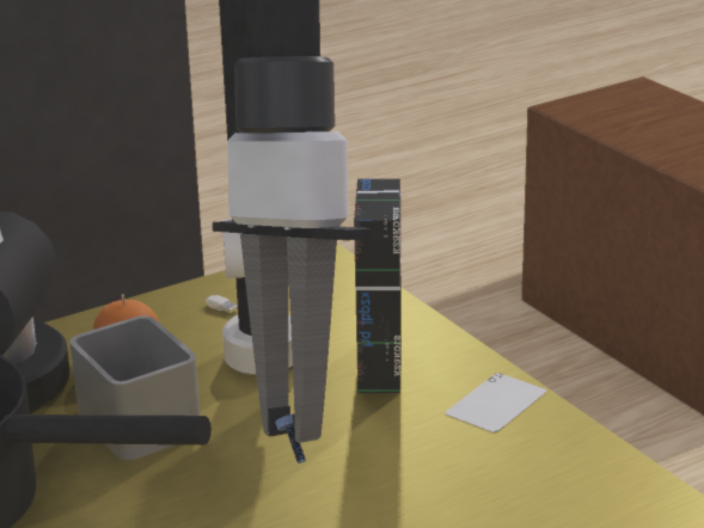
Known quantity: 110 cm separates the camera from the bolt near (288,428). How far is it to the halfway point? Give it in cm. 55 cm
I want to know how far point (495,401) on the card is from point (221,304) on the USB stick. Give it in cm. 37 cm
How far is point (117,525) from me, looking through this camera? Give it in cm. 148.5 cm
